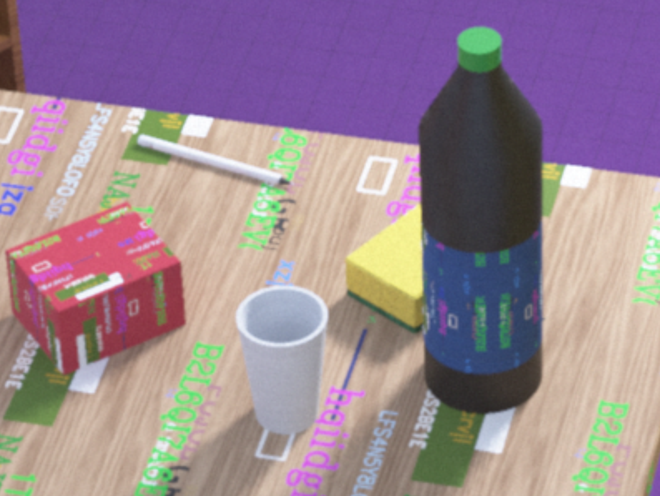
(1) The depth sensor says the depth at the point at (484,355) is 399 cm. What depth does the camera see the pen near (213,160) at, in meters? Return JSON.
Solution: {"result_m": 4.35}
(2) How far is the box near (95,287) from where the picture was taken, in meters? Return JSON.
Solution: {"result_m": 4.08}
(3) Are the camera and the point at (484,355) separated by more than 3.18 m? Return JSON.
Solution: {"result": true}
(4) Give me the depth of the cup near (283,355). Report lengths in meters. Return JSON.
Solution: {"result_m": 3.94}
